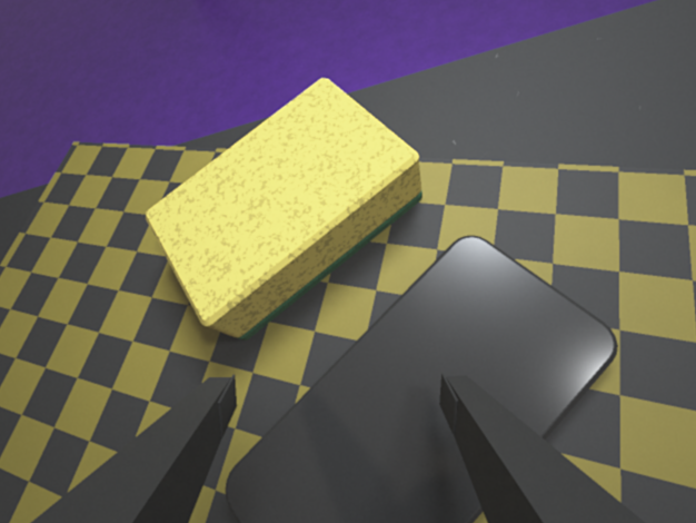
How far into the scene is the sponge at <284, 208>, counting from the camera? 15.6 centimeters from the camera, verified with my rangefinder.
15.6 centimeters
